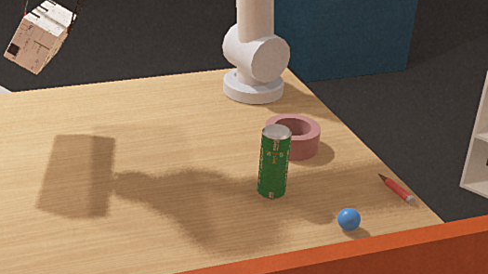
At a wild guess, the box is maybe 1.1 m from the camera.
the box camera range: 1.31 m
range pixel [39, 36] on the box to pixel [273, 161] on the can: 0.47 m
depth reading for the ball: 1.27 m
